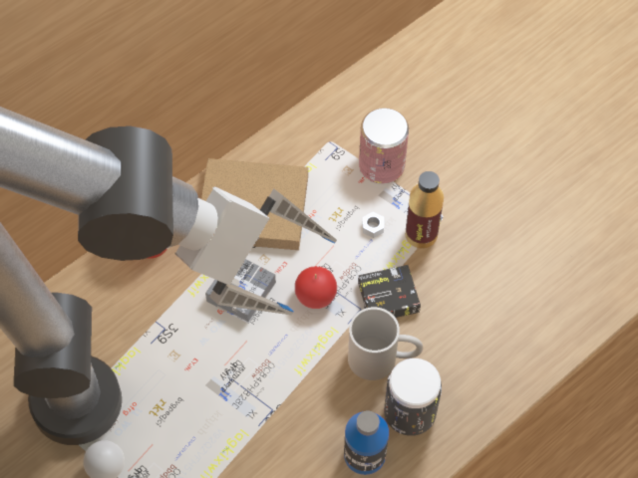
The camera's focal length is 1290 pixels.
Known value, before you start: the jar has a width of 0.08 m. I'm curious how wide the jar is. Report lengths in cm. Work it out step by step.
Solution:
Physical span = 8.0 cm (as stated)
No estimate is needed, so the answer is 8.0 cm.
